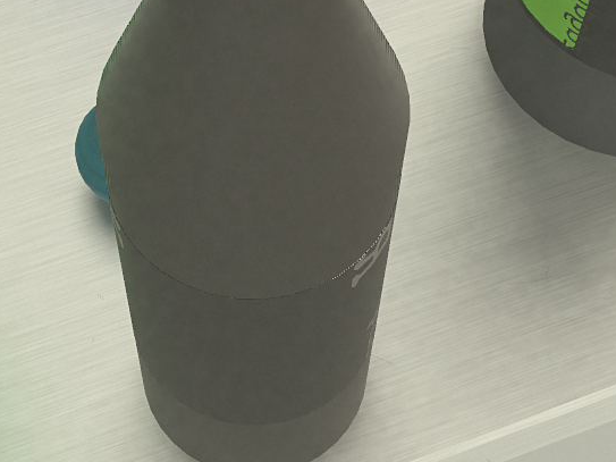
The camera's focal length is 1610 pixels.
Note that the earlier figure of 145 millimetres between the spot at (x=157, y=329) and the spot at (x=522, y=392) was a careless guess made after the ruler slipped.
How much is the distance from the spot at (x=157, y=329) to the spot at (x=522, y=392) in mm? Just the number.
122
